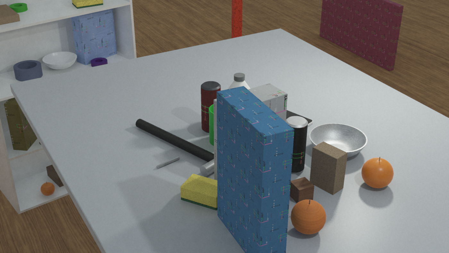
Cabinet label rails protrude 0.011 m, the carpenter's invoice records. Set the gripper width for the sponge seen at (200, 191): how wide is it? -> 0.09 m
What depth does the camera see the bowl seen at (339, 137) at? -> 1.53 m
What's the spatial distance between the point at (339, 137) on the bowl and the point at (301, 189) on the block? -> 0.3 m
